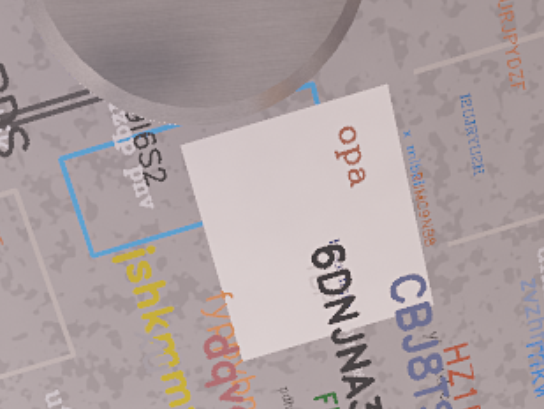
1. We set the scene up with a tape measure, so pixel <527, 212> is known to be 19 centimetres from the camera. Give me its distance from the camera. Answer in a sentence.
That's 19 centimetres.
